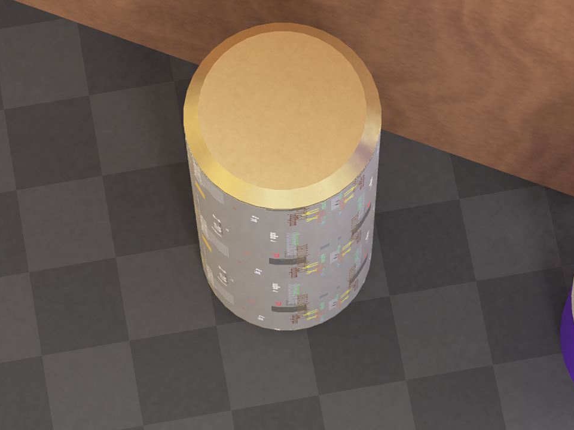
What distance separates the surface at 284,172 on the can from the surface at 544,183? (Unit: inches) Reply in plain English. As the crow flies, the surface at 284,172 on the can to the surface at 544,183 is 6.3 inches.
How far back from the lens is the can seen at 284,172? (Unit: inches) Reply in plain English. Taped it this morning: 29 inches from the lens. Seen from the camera, the can seen at 284,172 lies at a depth of 29 inches.
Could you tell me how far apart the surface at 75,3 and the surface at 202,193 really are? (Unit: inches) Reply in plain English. A string stretched from the surface at 75,3 to the surface at 202,193 would measure 5.4 inches.
